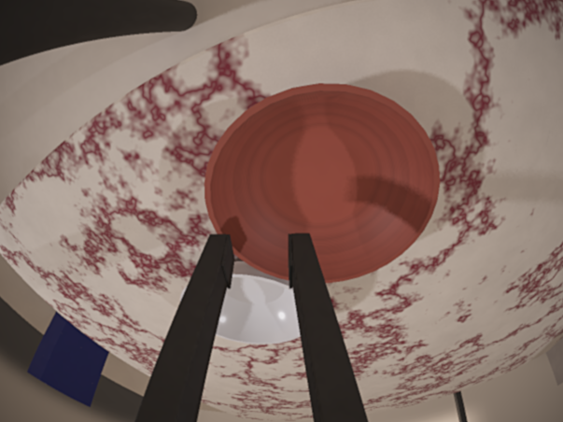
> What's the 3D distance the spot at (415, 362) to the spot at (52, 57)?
About 1304 millimeters.
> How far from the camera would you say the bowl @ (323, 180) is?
About 149 millimeters.
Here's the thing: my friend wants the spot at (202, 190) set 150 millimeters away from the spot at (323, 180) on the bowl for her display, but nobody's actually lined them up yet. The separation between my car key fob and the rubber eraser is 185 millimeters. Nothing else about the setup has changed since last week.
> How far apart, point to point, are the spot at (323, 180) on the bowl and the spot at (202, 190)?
About 75 millimeters.
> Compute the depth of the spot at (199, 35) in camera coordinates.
About 583 millimeters.
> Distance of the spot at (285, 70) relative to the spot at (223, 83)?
About 32 millimeters.
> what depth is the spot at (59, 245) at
About 209 millimeters.
